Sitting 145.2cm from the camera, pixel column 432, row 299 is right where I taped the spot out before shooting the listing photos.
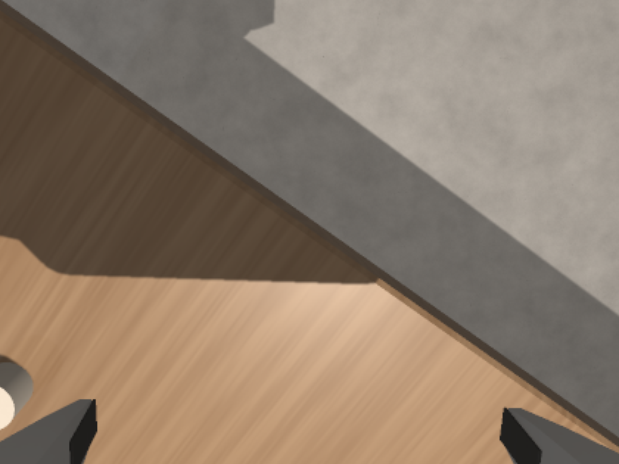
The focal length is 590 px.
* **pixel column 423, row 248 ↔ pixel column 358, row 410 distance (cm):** 116.4
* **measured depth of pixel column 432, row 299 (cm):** 145.2
